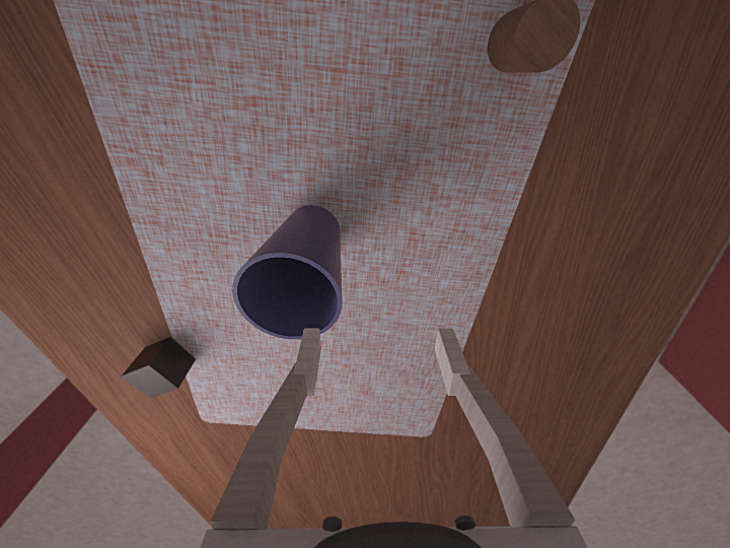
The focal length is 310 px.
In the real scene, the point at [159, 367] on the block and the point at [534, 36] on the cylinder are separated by 43.7 cm, point to point.
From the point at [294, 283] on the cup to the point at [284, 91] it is 14.7 cm.
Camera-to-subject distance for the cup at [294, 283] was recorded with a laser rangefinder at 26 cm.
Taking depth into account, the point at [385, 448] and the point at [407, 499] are 19.7 cm apart.
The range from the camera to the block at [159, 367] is 34.3 cm.
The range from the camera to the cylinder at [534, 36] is 17 cm.
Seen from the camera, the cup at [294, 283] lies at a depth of 26 cm.
